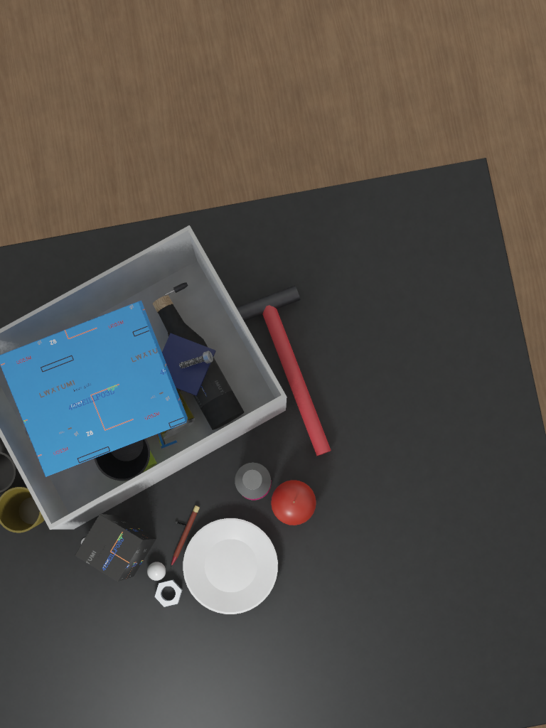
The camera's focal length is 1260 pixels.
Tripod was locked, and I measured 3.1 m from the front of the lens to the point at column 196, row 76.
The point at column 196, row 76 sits 3.1 m from the camera.
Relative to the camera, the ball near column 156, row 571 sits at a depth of 2.04 m.
